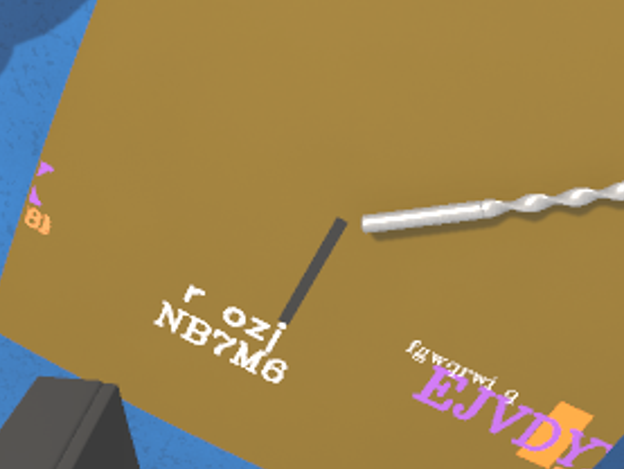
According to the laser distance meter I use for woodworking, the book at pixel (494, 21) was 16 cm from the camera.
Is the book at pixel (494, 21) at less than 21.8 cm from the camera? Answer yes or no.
yes
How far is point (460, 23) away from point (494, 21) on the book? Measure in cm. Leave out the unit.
0.6
